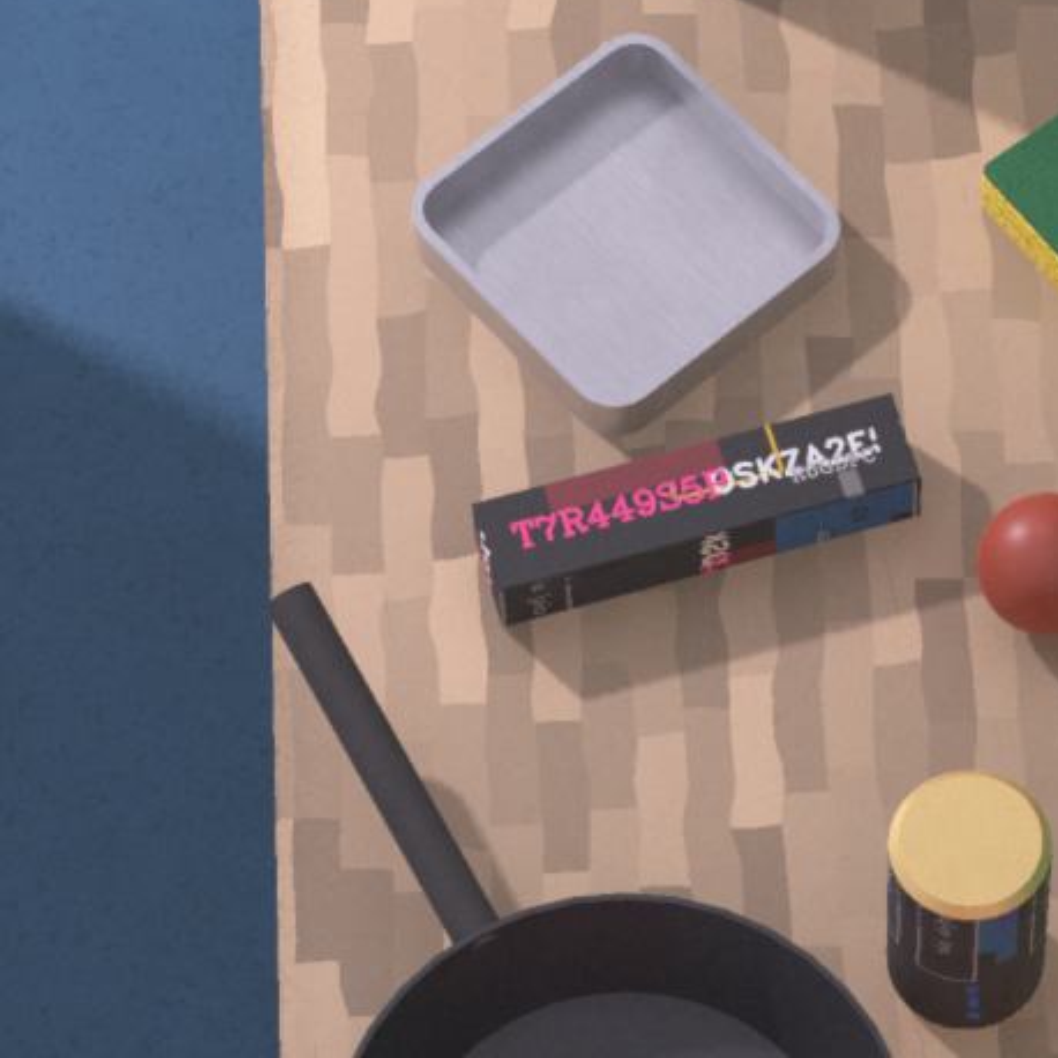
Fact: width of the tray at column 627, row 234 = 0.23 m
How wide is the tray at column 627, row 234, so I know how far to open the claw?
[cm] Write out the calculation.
Actual size = 23.0 cm (your figure)
Answer: 23.0 cm
